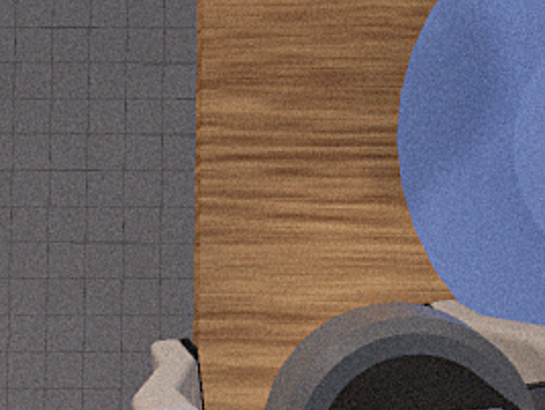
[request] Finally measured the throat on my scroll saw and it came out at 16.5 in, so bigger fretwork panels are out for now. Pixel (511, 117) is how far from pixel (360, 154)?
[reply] 2 in
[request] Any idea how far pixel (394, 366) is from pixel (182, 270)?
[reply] 38.4 in
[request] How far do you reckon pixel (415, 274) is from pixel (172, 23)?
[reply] 28.9 in
